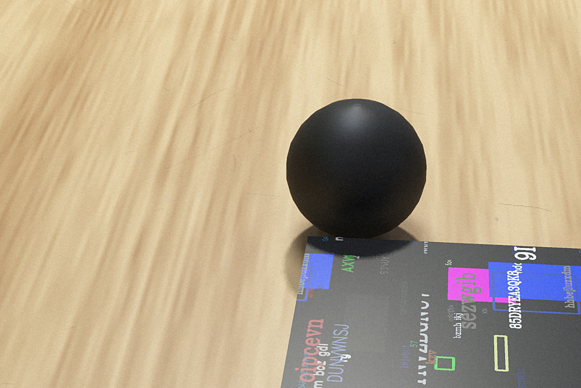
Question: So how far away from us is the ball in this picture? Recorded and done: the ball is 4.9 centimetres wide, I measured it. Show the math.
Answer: Real size ≈ 4.9 cm (given)
Edge pixels: (286, 165), (426, 171)
Size in pixels = √((426 - 286)² + (171 - 165)²) = 140 px
Focal length ≈ 1560 px
Depth = focal length · real size / size in pixels = 1560 · 4.9 / 140 = 54.6 cm
